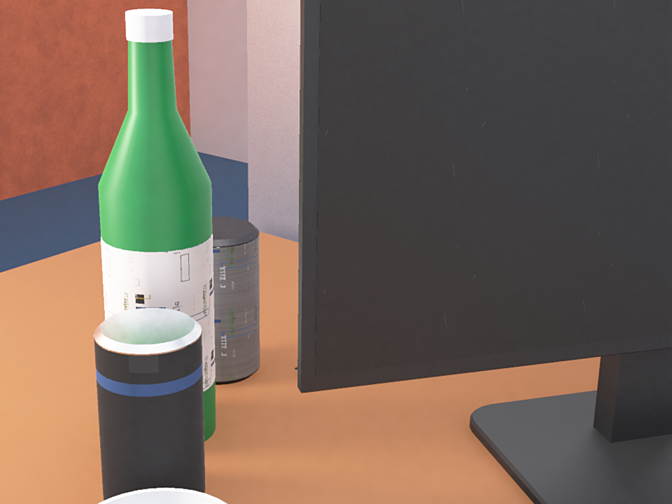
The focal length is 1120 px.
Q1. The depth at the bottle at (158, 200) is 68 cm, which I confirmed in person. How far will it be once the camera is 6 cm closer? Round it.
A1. 62 cm.

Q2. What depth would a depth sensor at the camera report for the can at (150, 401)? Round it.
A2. 63 cm.

